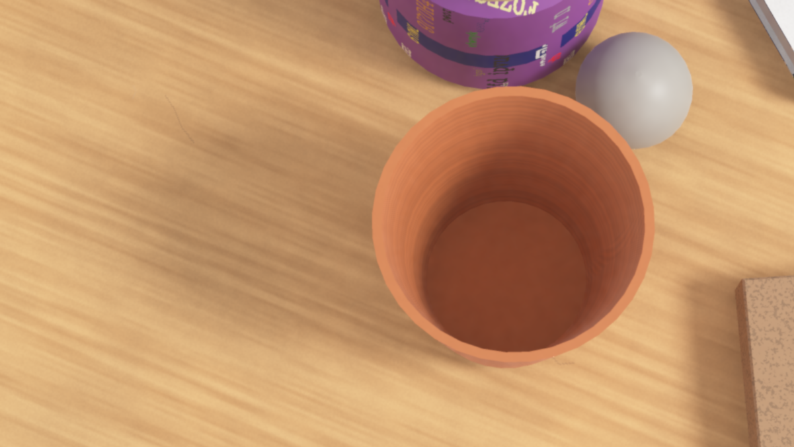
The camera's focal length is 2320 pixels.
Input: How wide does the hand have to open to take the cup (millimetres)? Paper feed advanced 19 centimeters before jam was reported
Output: 86 millimeters
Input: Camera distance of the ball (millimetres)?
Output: 769 millimeters
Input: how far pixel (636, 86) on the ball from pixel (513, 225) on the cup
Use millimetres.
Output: 66 millimeters
